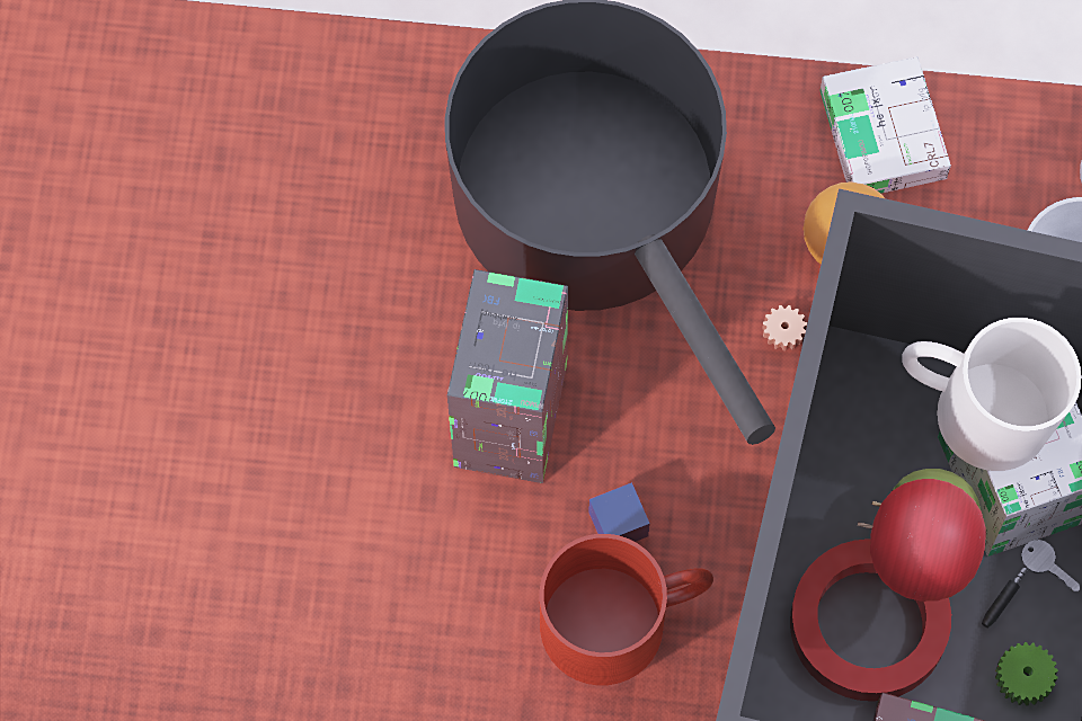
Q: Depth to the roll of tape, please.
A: About 218 cm
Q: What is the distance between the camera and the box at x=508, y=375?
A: About 211 cm
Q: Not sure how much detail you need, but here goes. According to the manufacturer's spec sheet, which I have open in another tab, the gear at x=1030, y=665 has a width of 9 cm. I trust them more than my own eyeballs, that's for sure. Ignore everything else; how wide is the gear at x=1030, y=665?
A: 9 cm
